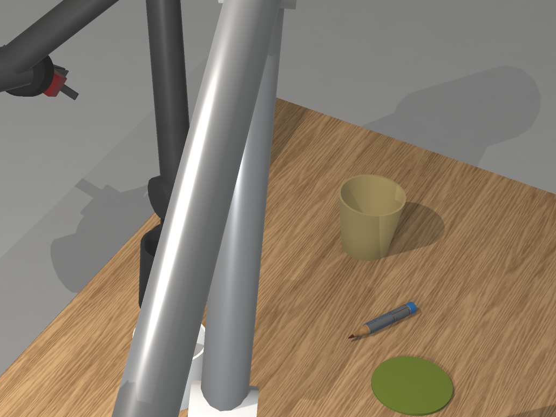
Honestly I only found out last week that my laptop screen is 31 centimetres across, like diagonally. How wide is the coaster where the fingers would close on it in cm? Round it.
Around 10 centimetres, I'd say.
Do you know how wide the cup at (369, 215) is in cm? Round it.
Somewhere near 8 centimetres.
